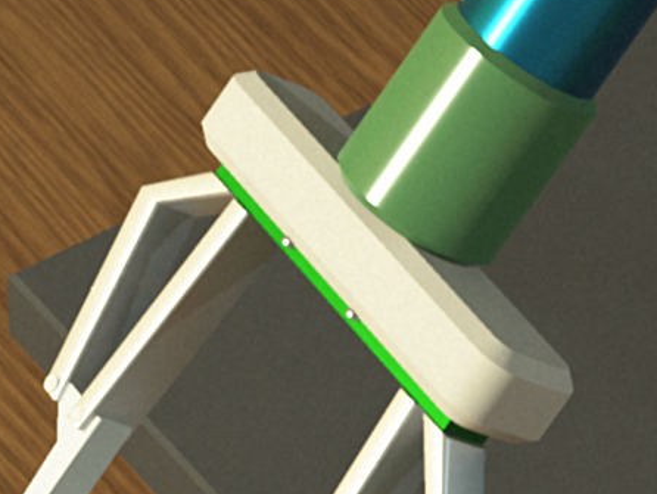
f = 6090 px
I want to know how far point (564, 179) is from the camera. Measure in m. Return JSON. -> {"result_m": 1.99}
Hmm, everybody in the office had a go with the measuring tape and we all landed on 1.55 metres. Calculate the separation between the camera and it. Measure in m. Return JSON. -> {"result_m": 1.55}
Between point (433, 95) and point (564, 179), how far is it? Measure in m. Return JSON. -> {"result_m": 0.31}
